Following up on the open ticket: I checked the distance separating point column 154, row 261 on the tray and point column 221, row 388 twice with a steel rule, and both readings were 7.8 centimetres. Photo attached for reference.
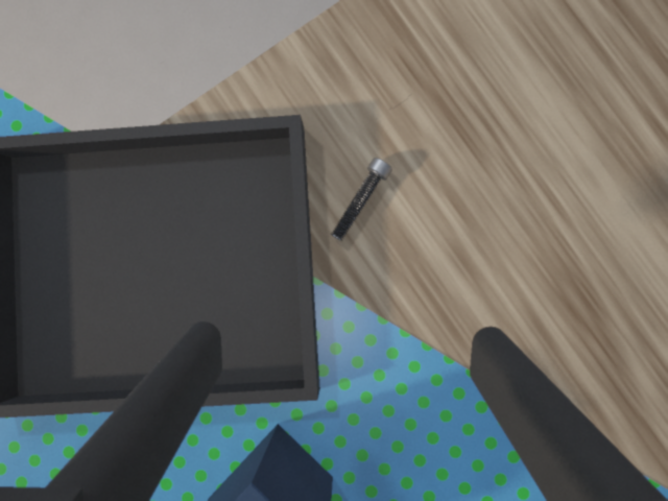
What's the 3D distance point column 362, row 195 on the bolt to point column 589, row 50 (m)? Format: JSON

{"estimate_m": 0.151}

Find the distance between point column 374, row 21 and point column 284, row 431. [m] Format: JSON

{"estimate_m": 0.232}

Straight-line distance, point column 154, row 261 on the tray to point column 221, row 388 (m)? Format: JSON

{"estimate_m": 0.078}

